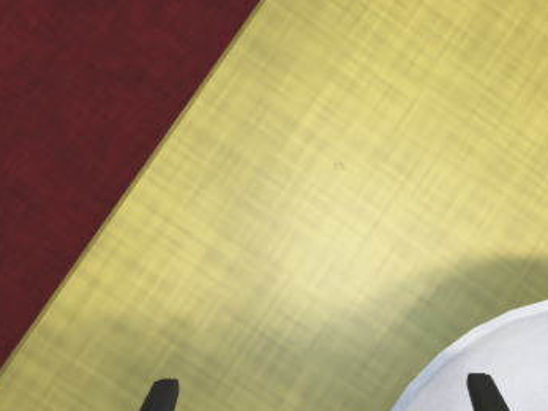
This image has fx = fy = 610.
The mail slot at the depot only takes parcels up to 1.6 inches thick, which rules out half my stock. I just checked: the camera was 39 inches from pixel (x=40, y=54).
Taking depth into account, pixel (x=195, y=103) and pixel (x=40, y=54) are 33.2 inches apart.
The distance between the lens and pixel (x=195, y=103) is 9.4 inches.
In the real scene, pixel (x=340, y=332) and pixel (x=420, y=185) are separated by 2.6 inches, point to point.
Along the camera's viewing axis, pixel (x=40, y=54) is 39 inches out.
